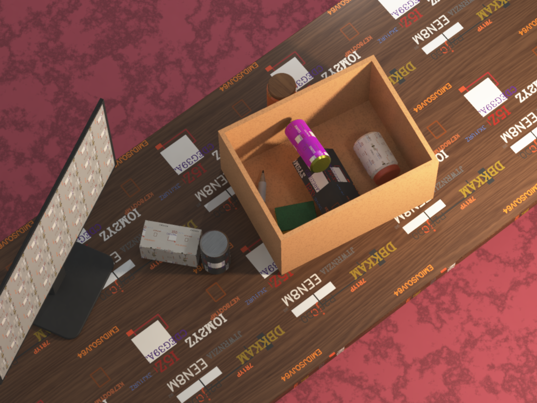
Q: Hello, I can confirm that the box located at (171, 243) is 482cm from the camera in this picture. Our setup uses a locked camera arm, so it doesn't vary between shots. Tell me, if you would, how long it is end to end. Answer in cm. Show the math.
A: Depth ≈ 482.0 cm (from the question)
Opposite edges: (141, 238), (199, 248)
Size in the image = √((199 − 141)² + (248 − 238)²) = 59 px
Focal length ≈ 2120 px
True size = depth × size in the image ÷ focal length = 482.0 × 59 ÷ 2120 = 13.4 cm
